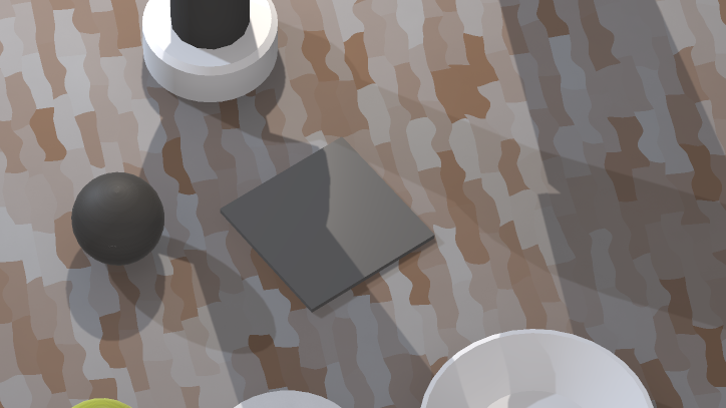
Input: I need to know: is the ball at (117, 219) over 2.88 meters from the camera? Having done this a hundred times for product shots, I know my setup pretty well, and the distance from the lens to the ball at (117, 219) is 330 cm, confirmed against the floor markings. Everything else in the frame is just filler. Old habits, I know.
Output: Yep
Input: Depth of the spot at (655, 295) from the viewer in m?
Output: 3.34
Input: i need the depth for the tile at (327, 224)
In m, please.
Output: 3.37
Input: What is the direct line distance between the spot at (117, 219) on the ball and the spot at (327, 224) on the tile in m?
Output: 0.17
